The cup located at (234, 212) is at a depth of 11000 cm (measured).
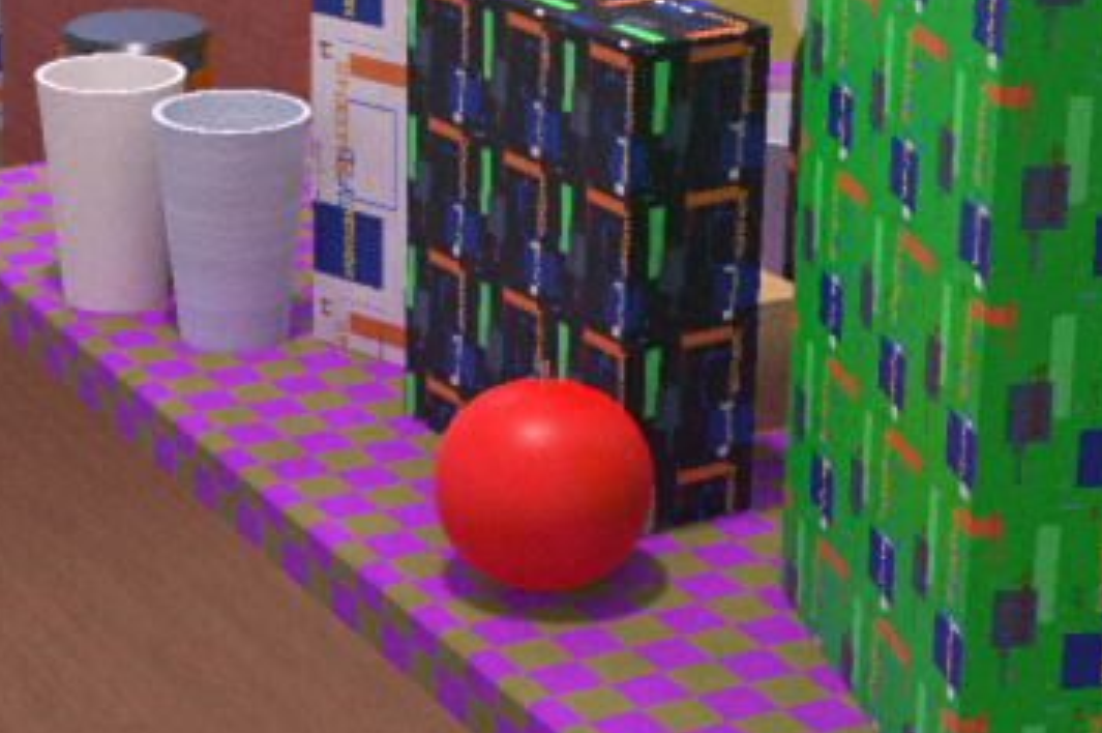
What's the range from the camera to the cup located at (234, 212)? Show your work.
11000 cm can't be right, so I'll go by the picture.
Real size ≈ 5.7 cm
Endpoints: (169, 222), (299, 222)
Size in the image = 299 - 169 = 130 px
Focal length ≈ 3170 px
Depth = focal length · real size / size in the image = 3170 · 5.7 / 130 = 139.0 cm
